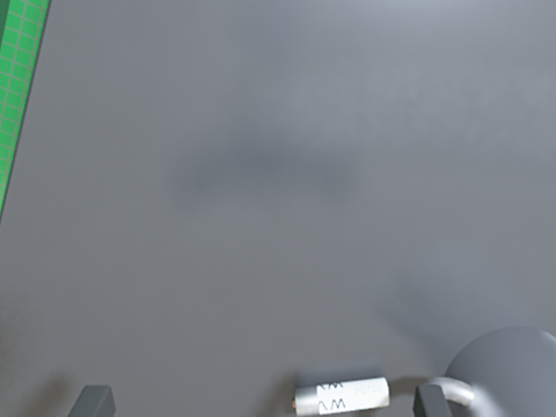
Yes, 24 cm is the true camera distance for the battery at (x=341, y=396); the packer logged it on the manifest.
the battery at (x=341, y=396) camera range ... 24 cm
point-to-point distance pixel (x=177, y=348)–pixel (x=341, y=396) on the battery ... 9 cm
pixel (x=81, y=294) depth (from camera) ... 22.9 cm
